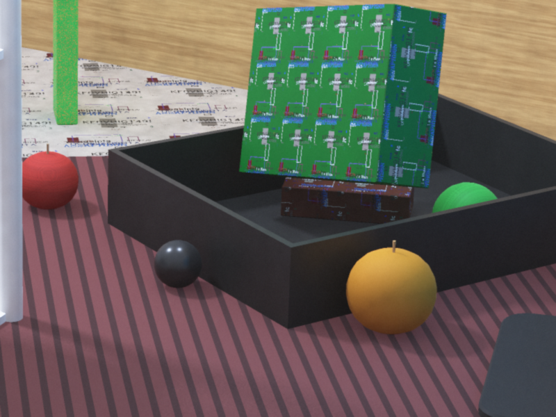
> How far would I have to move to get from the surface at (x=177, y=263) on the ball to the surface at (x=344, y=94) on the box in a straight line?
0.22 meters.
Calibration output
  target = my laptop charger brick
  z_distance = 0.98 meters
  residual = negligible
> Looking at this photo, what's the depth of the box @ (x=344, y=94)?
1.92 meters.
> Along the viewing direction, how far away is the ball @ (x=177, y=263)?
1.87 meters.
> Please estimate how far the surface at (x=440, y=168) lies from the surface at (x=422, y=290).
0.46 meters.
